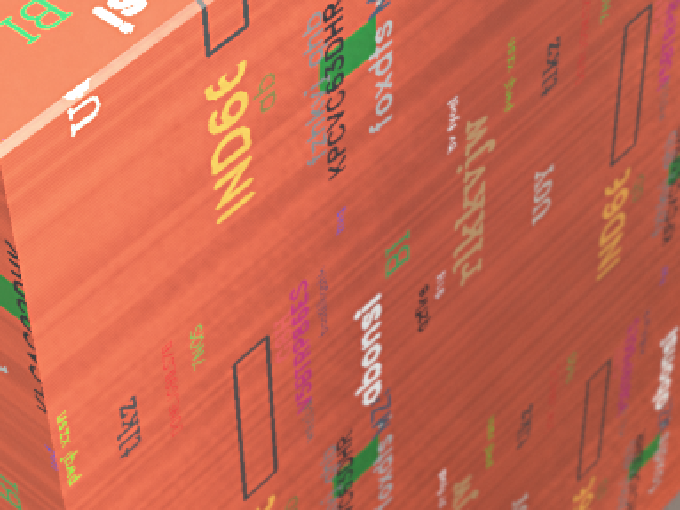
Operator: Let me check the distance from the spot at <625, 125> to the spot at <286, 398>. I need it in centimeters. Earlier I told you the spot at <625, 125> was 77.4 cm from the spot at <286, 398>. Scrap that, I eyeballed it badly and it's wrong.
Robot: ~7.2 cm
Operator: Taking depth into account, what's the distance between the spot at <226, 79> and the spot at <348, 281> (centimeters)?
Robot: ~5.1 cm
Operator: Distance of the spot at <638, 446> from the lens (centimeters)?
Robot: ~39.5 cm
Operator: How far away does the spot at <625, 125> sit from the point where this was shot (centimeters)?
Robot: ~31.7 cm
